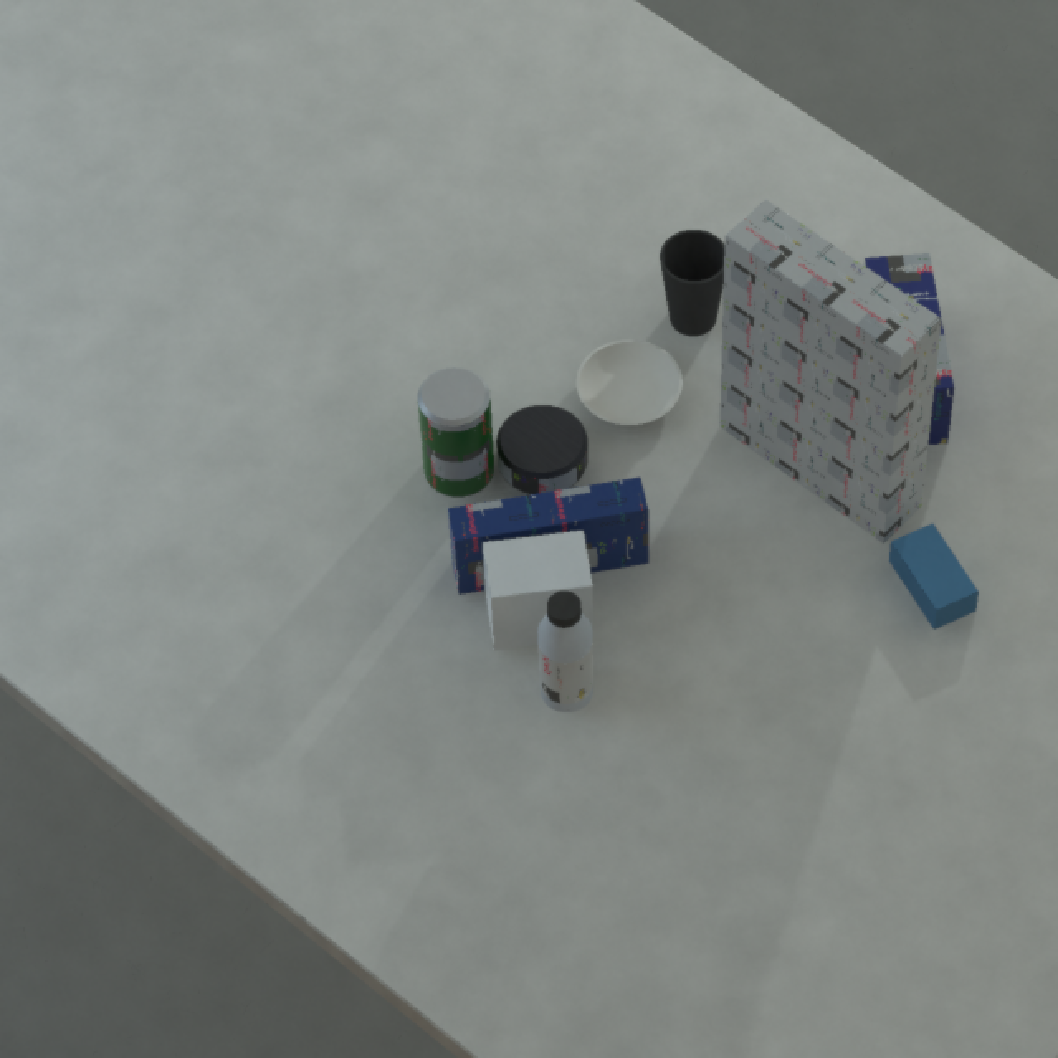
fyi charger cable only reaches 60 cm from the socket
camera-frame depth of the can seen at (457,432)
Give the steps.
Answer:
Physical span ~ 6.6 cm
Opposite edges: (419, 434), (492, 429)
Span in pixels = sqrt((492 - 419)**2 + (434 - 429)**2) = 73 px
Focal length ~ 3650 px
Depth = focal length * physical span / span in pixels = 3650 * 6.6 / 73 = 330.0 cm
